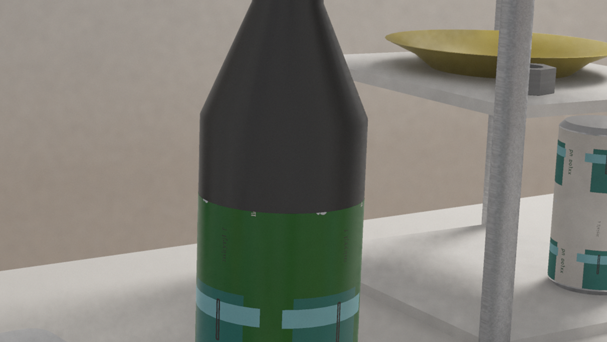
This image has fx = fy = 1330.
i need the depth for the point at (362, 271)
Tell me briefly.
Looks like 100.1cm.
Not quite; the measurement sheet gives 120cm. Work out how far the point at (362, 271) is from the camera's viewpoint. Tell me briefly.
I'll go with the given 120cm.
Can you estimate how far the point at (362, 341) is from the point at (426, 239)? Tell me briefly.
Straight line: 29.2cm.
